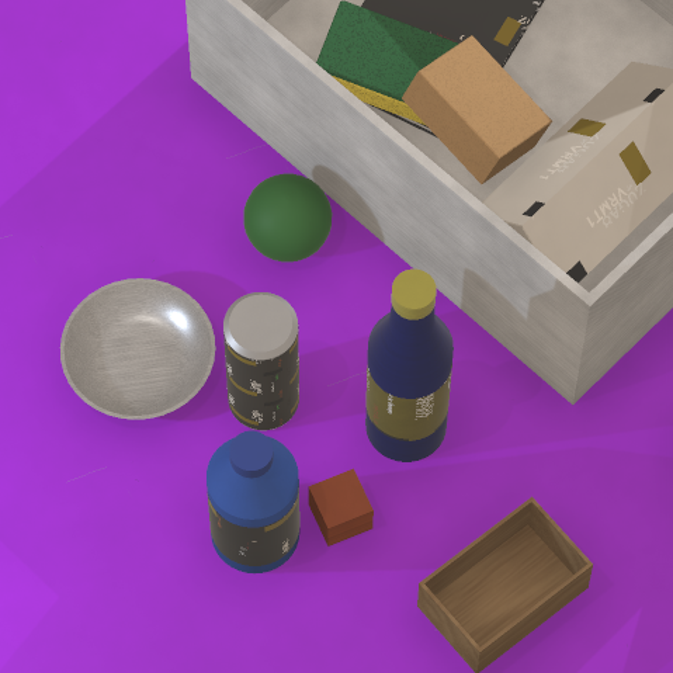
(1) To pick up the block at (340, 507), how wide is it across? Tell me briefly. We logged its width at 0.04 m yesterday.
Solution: 0.04 m, going by the figure you gave.
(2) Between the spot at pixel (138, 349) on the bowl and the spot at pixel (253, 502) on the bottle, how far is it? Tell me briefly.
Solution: 0.23 m
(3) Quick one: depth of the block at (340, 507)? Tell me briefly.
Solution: Depth: 2.36 m.
